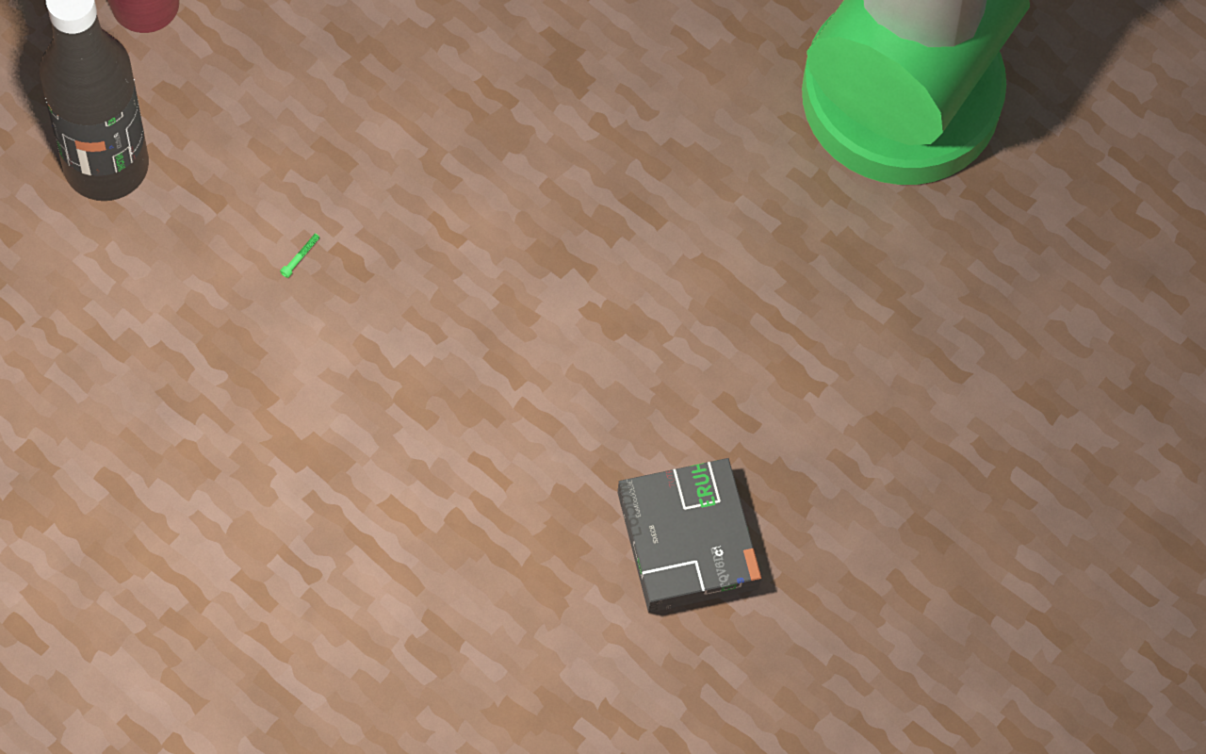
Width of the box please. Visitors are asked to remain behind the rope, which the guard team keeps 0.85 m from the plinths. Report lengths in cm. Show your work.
Distance ≈ 220.9 cm
Edge pixels: (632, 549), (746, 520)
Apparent size = √((746 - 632)² + (549 - 520)²) = 118 px
Focal length ≈ 3330 px
Real size = distance · apparent size / focal length = 220.9 · 118 / 3330 = 7.8 cm
